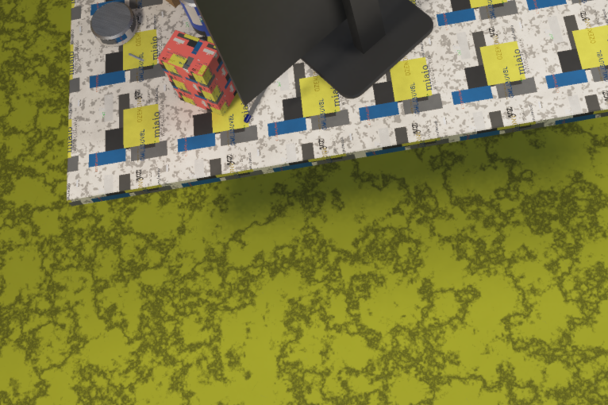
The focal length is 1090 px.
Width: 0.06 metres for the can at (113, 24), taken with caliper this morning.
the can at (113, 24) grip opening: 0.06 metres
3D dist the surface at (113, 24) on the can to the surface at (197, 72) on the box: 0.22 metres
